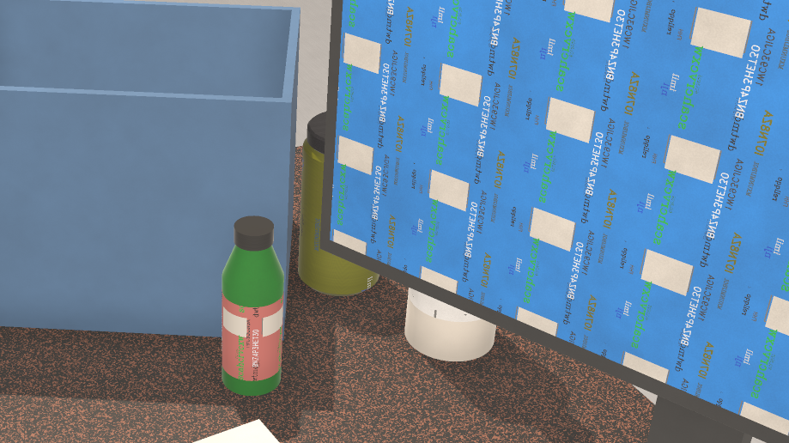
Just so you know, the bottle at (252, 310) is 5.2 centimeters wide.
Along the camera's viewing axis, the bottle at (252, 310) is 105.4 centimeters out.
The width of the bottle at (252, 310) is 5.2 centimeters.
